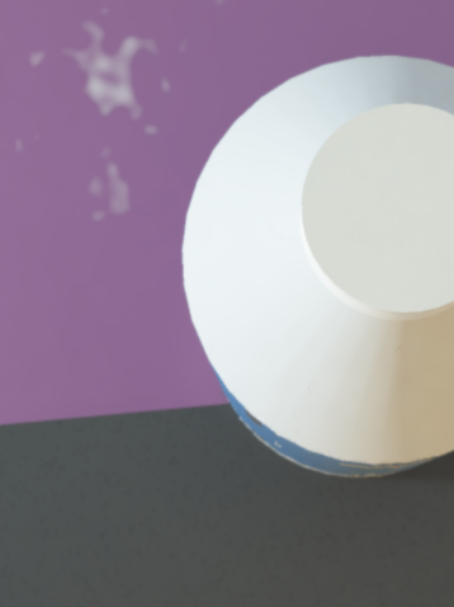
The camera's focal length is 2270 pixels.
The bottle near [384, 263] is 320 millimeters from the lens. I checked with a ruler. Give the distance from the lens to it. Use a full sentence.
The z-distance from the camera to the bottle near [384, 263] is 320 millimeters.

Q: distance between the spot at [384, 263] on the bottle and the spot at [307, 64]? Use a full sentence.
The vector from the spot at [384, 263] on the bottle to the spot at [307, 64] has a length of 212 millimeters.

